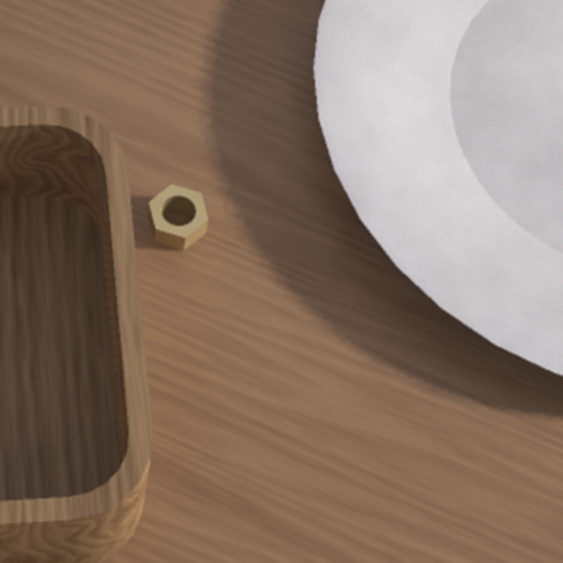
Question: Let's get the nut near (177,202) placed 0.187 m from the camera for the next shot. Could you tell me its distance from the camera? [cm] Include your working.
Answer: Physical size ≈ 2.2 cm
Edge pixels: (149, 209), (207, 226)
Size in the image = √((207 - 149)² + (226 - 209)²) = 60 px
Focal length ≈ 1740 px
Distance from the camera = focal length × physical size / size in the image = 1740 × 2.2 / 60 = 63.8 cm
